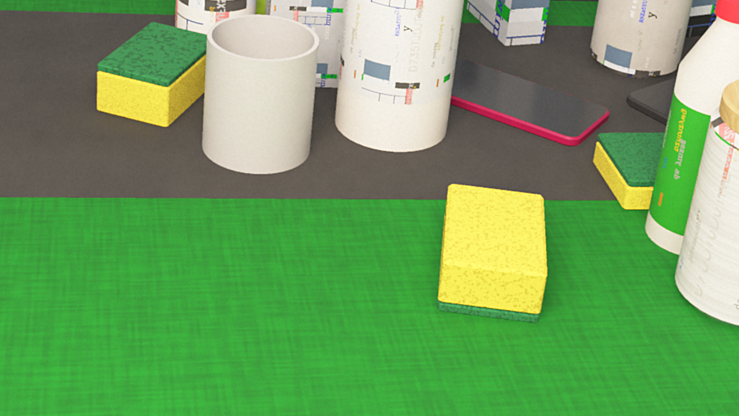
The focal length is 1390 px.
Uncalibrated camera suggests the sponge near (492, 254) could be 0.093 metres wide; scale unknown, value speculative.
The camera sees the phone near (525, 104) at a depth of 1.132 metres.
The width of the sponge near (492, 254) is 0.066 metres.
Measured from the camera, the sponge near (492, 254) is 0.871 metres away.
